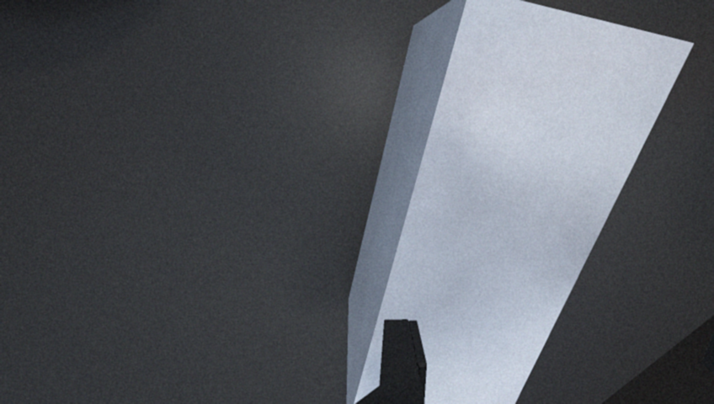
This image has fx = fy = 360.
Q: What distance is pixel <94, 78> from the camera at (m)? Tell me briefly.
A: Its depth is about 0.156 m.
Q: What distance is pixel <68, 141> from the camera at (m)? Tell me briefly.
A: It's about 0.165 m away.
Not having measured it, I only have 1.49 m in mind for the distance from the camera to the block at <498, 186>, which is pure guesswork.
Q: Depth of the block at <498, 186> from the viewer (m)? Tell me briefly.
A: 0.093 m or so.
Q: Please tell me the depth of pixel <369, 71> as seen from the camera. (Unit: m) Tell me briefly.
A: 0.156 m.
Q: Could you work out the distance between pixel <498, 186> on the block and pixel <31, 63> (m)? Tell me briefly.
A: It's about 0.194 m.
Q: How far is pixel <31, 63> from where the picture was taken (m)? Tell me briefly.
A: It's about 0.153 m away.
